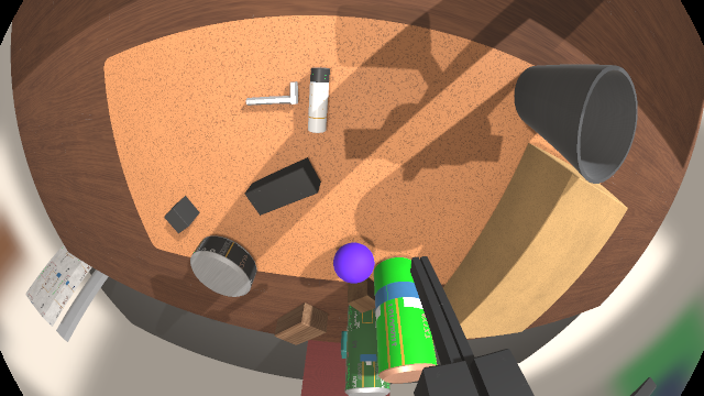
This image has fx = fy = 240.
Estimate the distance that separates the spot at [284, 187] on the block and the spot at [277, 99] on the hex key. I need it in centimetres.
7.3
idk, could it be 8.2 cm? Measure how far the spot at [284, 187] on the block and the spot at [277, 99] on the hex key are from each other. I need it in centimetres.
7.3
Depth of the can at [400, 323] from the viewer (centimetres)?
19
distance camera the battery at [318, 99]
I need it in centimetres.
16.3
